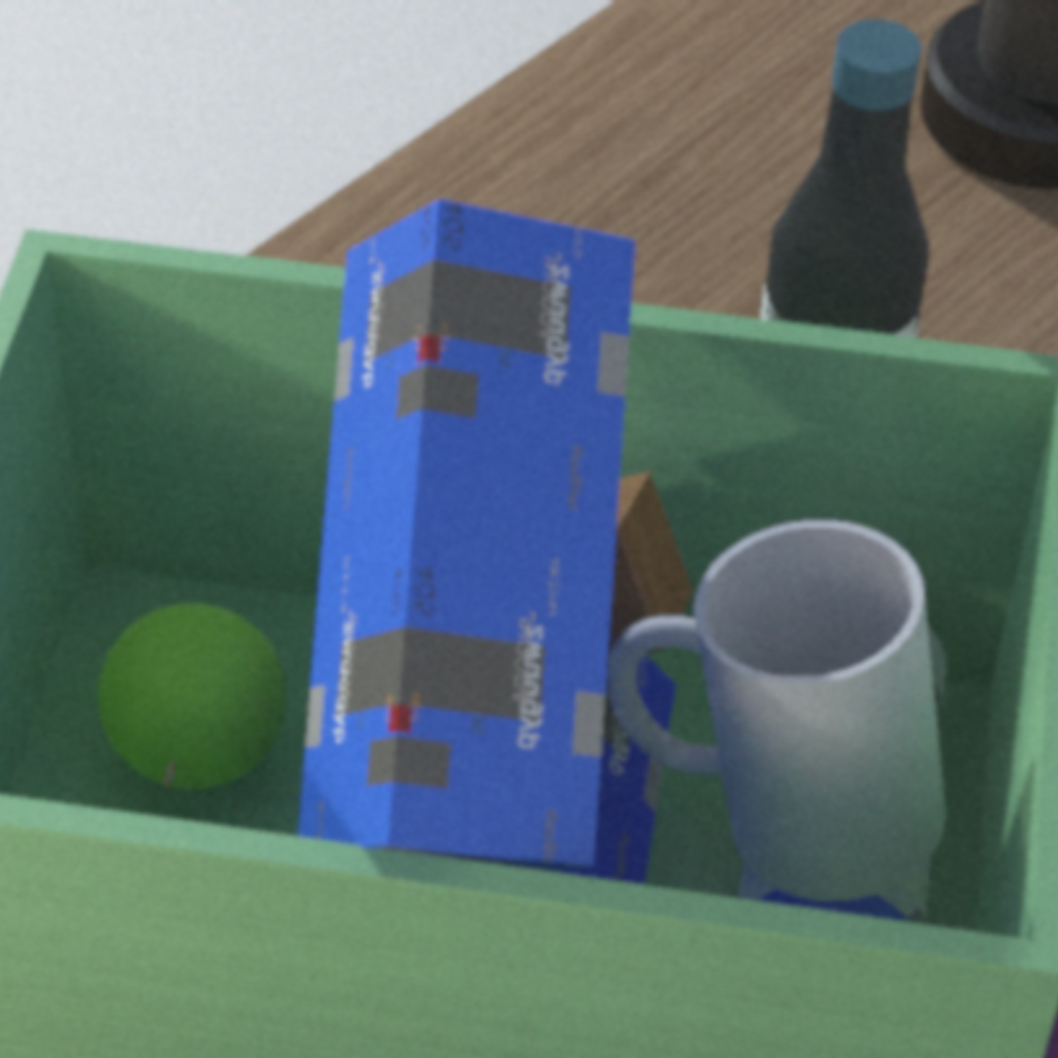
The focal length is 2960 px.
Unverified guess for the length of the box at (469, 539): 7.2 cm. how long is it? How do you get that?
Distance from the camera ≈ 88.5 cm
Opposite edges: (445, 857), (498, 213)
Size in the image = √((498 - 445)² + (857 - 213)²) = 646 px
Physical size = distance from the camera · size in the image / focal length = 88.5 · 646 / 2960 = 19.3 cm
